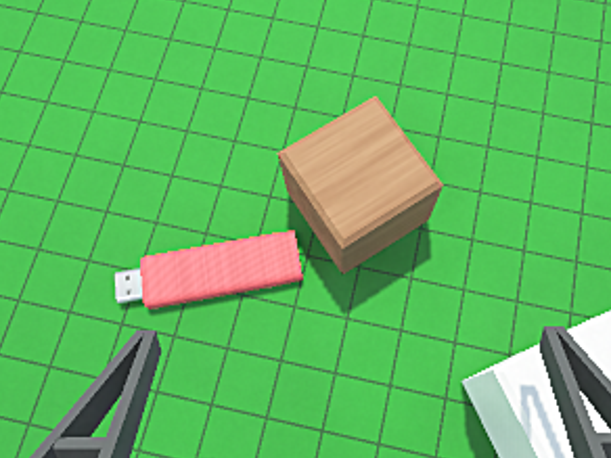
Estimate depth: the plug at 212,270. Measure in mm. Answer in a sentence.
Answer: That's 156mm.
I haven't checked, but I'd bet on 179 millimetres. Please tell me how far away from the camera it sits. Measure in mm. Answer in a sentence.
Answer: The plug at 212,270 sits about 156mm away.
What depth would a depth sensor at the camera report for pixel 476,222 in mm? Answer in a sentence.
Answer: Its depth is about 160mm.
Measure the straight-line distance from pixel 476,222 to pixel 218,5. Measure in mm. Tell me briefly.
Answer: roughly 101mm
